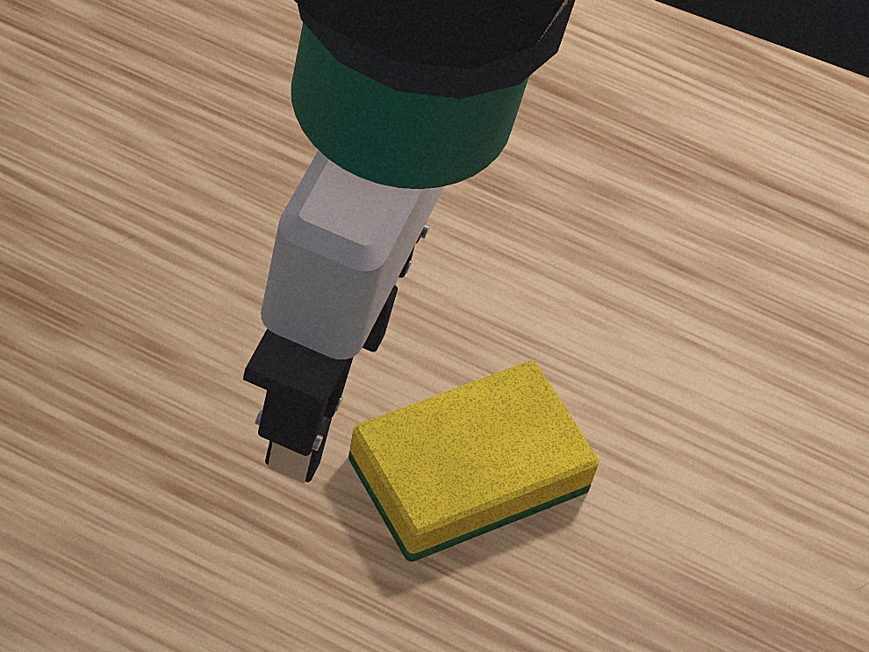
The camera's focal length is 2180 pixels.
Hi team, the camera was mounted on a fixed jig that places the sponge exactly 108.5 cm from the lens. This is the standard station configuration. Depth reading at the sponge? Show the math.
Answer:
Depth ≈ 108.5 cm (from the question)
So the depth is 108.5 cm.
